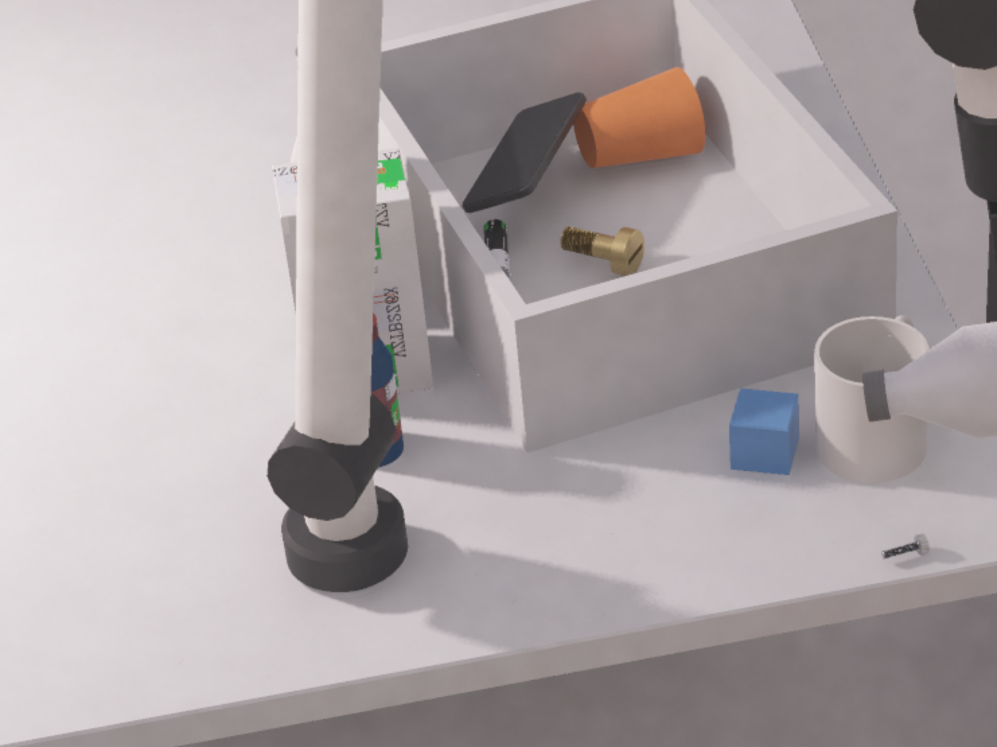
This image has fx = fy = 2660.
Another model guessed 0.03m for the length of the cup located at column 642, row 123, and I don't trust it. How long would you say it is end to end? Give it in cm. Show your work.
Distance from the camera ≈ 217.6 cm
Opposite edges: (576, 138), (700, 107)
Size in the image = √((700 - 576)² + (138 - 107)²) = 128 px
Actual size = distance from the camera · size in the image / focal length = 217.6 · 128 / 2660 = 10.5 cm
